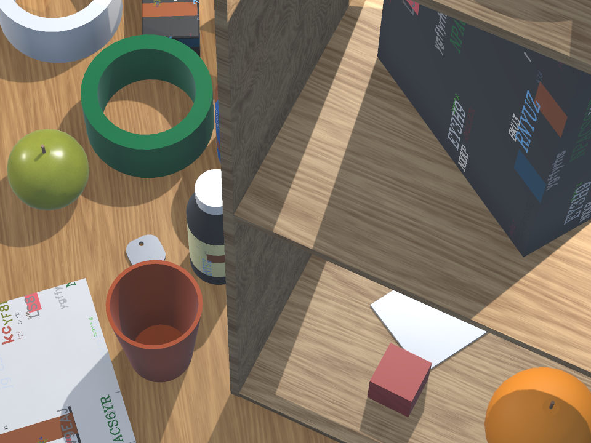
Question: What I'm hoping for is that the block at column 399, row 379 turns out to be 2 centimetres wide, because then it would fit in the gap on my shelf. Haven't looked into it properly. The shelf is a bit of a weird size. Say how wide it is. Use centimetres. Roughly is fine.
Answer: 4

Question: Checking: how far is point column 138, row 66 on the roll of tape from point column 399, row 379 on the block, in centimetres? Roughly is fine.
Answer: 34

